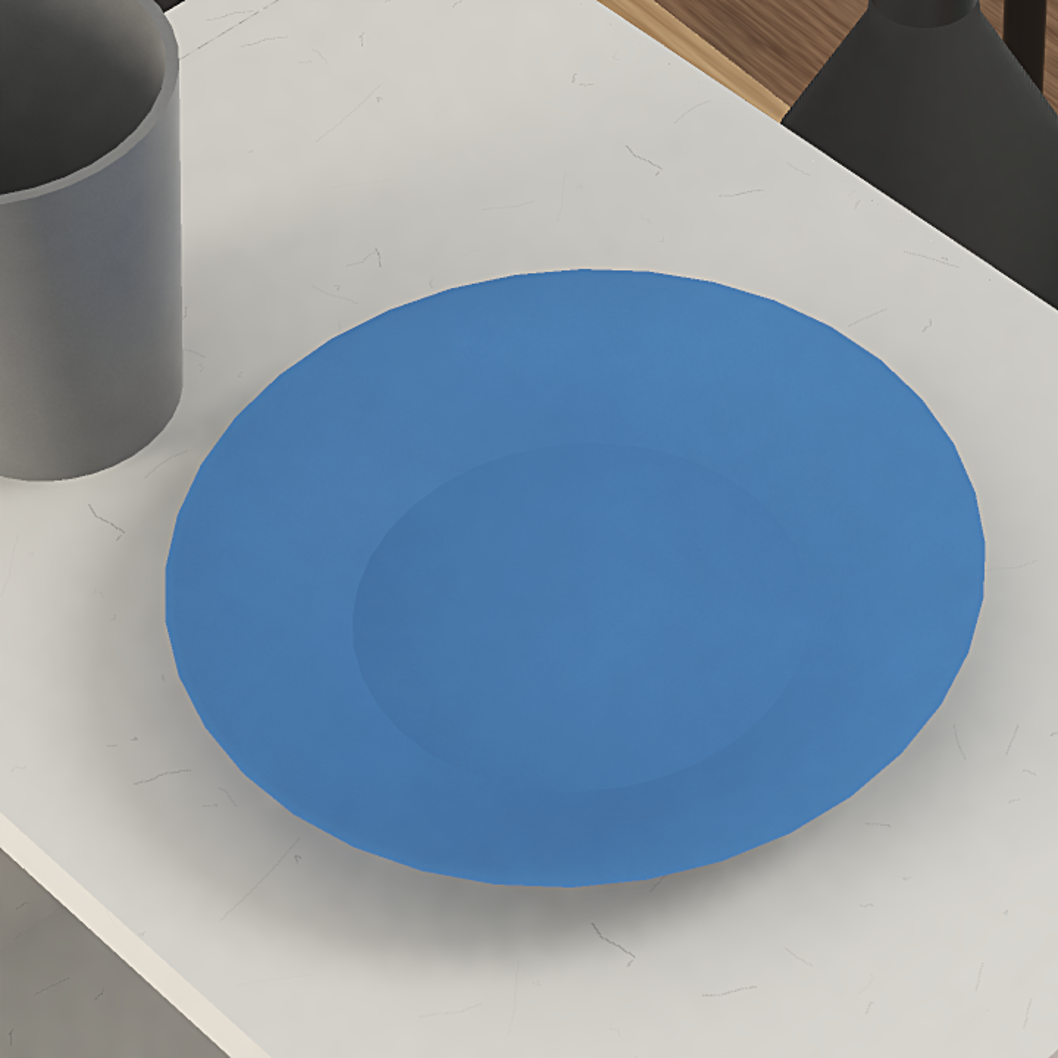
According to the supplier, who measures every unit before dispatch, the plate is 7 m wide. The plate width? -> It looks closer to 7 inches, so I'd double-check that 7 m.
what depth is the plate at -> 35 inches
